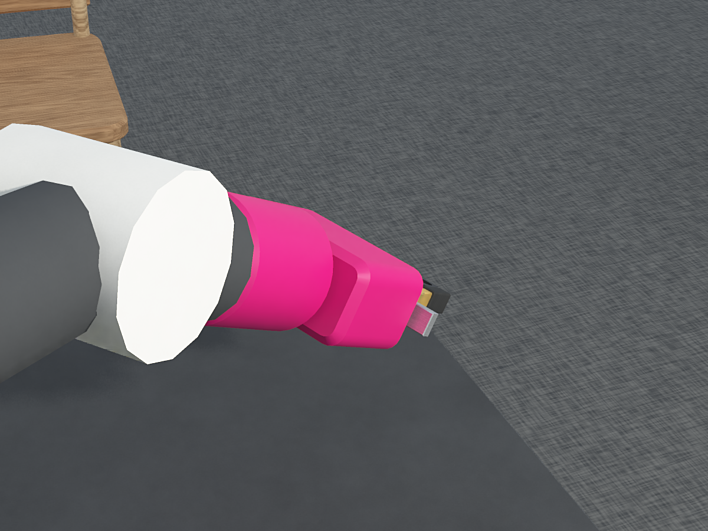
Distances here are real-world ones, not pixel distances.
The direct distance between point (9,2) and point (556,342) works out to 113 cm.
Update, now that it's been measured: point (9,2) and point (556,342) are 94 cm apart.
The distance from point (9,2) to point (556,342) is 94 cm.
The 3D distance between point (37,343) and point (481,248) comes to 181 cm.
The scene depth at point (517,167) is 240 cm.
